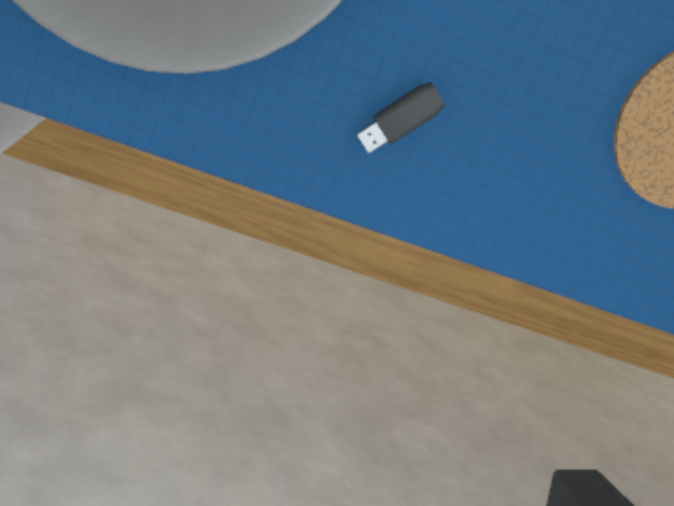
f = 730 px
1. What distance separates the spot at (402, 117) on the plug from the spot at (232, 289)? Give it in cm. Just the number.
79.8
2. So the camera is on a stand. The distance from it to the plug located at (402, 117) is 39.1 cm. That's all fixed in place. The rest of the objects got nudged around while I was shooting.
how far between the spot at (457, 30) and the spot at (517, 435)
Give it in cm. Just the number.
81.9
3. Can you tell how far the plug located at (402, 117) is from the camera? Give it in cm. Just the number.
39.1
